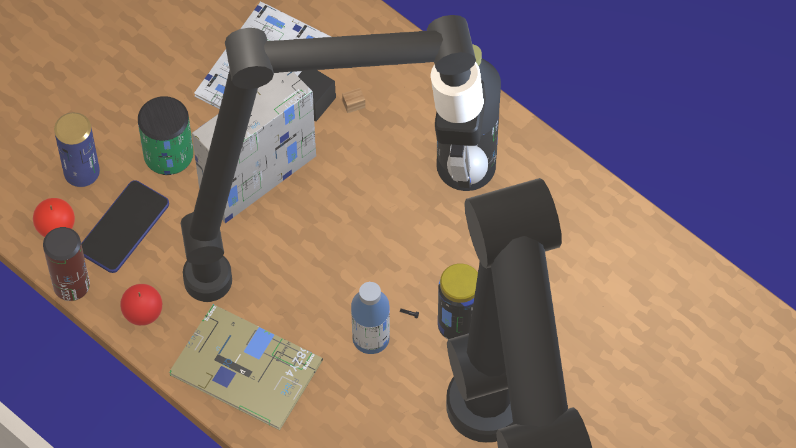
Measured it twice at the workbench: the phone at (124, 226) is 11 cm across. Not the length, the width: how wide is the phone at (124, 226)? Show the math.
Physical size ≈ 11.0 cm, as given
Answer: 11.0 cm
